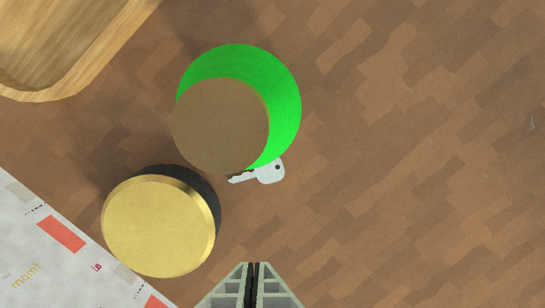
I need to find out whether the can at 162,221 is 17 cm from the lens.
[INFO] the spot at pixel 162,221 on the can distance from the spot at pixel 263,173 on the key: 8 cm
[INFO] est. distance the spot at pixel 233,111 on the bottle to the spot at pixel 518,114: 24 cm
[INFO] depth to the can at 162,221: 22 cm
